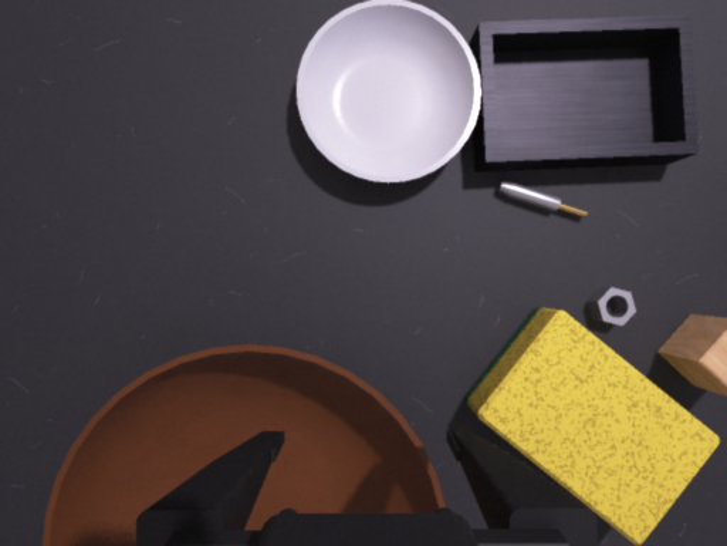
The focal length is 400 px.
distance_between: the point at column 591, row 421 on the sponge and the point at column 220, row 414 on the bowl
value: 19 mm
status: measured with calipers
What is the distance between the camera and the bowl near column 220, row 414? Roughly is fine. About 22 centimeters.
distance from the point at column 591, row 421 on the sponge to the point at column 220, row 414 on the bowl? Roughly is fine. That 19 mm doesn't fit this picture. I'd estimate 19 centimeters.
